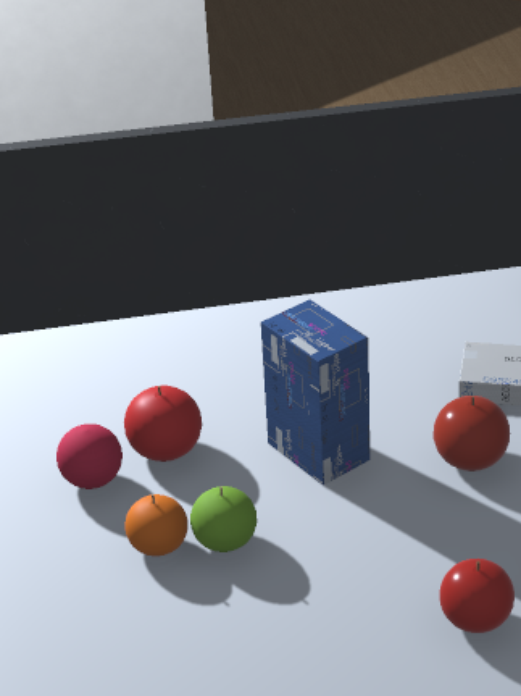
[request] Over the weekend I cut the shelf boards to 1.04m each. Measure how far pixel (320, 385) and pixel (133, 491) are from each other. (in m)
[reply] 0.23
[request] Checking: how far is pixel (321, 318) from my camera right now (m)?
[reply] 1.57
